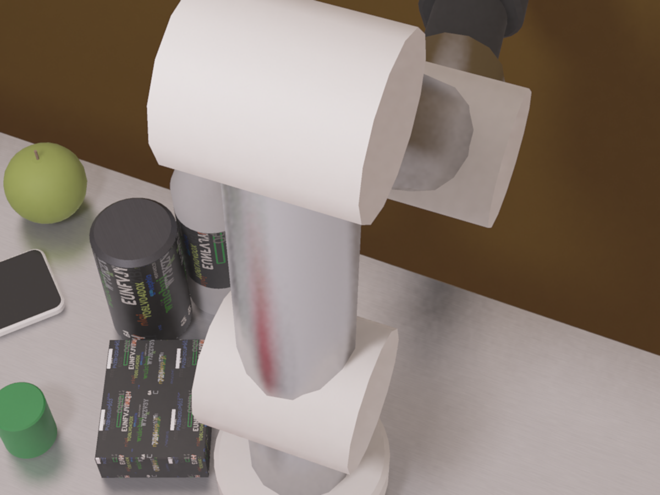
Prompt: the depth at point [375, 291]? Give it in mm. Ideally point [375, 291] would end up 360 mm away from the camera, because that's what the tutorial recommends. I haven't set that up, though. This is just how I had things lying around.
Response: The depth of point [375, 291] is 1007 mm.

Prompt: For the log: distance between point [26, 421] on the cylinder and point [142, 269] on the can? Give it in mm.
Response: Point [26, 421] on the cylinder and point [142, 269] on the can are 141 mm apart.

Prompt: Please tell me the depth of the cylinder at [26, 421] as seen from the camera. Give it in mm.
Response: The depth of the cylinder at [26, 421] is 884 mm.

